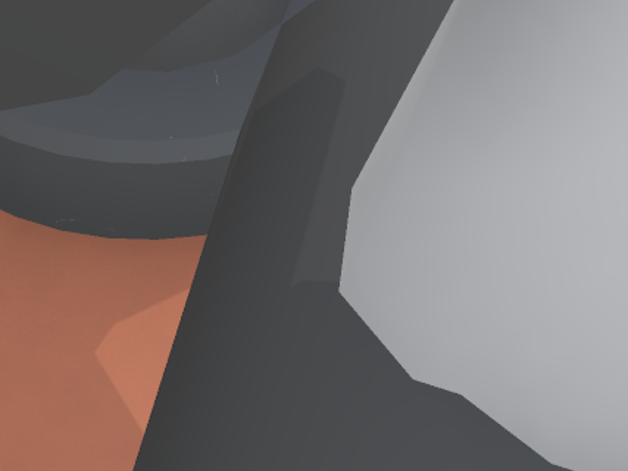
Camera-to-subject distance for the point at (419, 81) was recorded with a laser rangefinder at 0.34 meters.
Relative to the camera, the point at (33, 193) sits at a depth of 0.76 meters.
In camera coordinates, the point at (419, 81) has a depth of 0.34 meters.
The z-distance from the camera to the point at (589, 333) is 0.301 meters.
